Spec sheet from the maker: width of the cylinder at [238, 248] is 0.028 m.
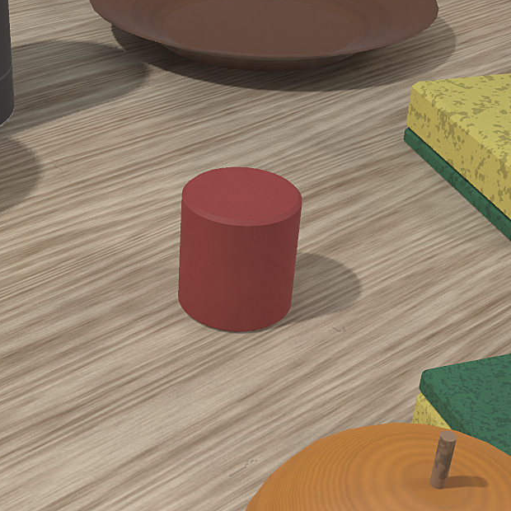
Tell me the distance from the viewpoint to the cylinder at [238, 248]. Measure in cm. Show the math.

Actual size = 2.8 cm, as given
Endpoints: (179, 247), (295, 251)
Apparent size = √((295 − 179)² + (251 − 247)²) = 116 px
Focal length ≈ 1000 px
Depth = focal length × actual size ÷ apparent size = 1000 × 2.8 ÷ 116 = 24.1 cm
